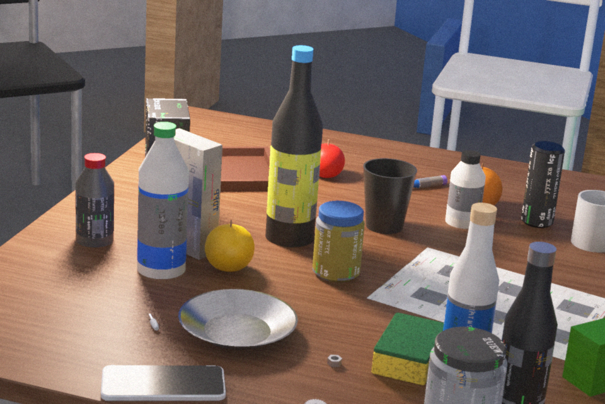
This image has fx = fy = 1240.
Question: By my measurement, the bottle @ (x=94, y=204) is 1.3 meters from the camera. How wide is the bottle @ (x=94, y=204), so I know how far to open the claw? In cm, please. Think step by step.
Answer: Distance from the camera ≈ 130.0 cm (your figure)
Edge pixels: (75, 200), (113, 200)
Size in pixels = 113 − 75 = 38 px
Physical size = distance from the camera × size in pixels ÷ focal length = 130.0 × 38 ÷ 1240 = 4.0 cm
